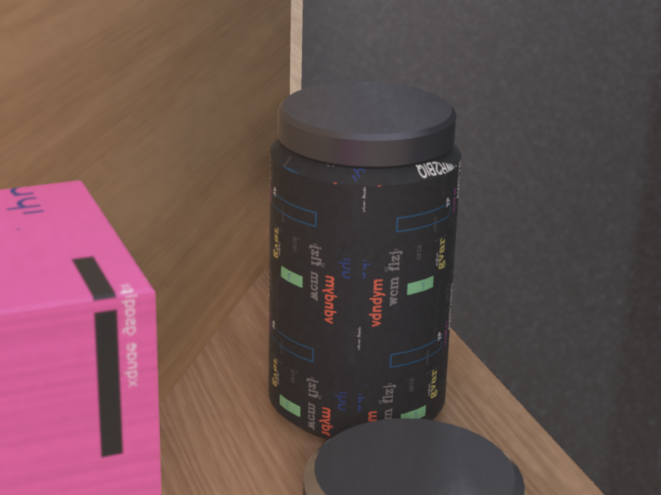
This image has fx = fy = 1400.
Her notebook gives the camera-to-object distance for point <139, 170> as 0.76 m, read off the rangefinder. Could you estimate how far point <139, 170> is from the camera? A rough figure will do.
0.76 m
